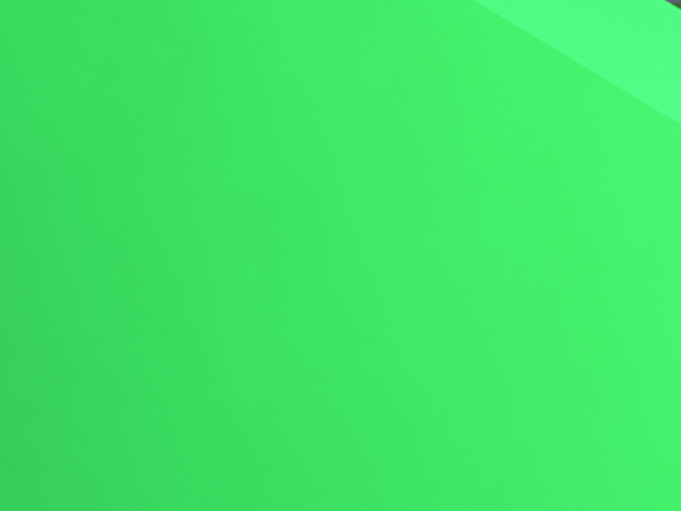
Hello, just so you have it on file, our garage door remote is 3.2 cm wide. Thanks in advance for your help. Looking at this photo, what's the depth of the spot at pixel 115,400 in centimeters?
About 67.3 cm
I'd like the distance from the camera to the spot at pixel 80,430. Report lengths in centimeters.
About 68.5 cm
